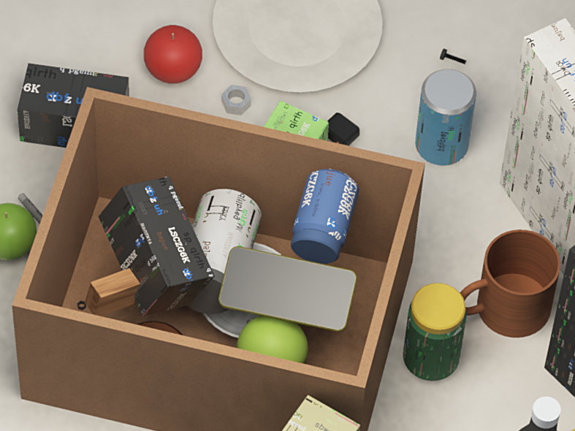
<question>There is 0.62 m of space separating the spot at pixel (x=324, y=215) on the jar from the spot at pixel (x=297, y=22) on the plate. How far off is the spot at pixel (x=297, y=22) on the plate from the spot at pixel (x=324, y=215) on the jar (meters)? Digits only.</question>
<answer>0.62</answer>
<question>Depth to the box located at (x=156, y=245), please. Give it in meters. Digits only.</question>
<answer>4.49</answer>
